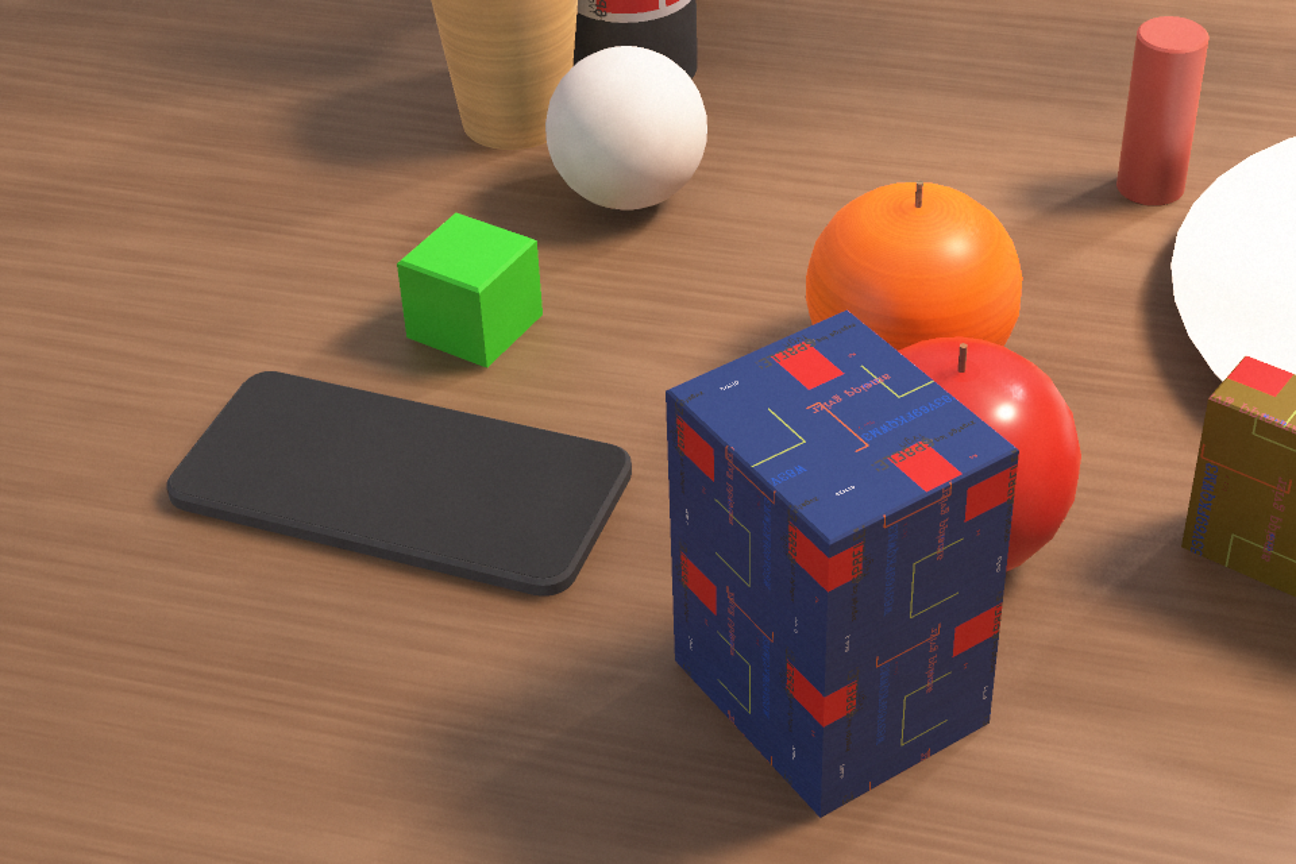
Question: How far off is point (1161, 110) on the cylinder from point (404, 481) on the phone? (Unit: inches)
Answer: 13.4

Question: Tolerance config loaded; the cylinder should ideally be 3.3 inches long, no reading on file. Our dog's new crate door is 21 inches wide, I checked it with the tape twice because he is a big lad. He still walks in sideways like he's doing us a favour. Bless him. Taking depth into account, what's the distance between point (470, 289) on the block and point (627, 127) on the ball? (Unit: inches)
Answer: 4.1

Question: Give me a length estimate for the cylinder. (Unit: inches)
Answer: 3

